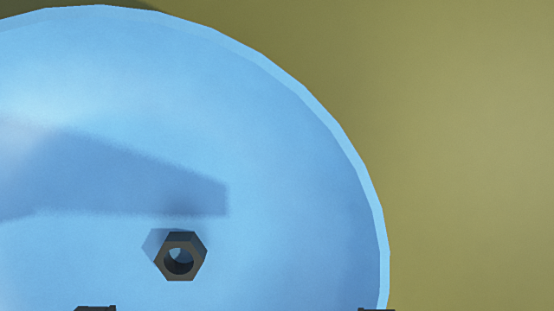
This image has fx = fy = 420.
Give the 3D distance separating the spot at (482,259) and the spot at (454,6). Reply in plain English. About 9.8 cm.
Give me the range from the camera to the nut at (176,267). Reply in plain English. I'd estimate 15.9 cm.
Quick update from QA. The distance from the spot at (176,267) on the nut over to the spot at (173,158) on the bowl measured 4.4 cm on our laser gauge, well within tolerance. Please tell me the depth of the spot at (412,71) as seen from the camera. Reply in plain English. The camera is 15.6 cm from the spot at (412,71).
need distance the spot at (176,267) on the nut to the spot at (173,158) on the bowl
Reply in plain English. Straight line: 4.4 cm.
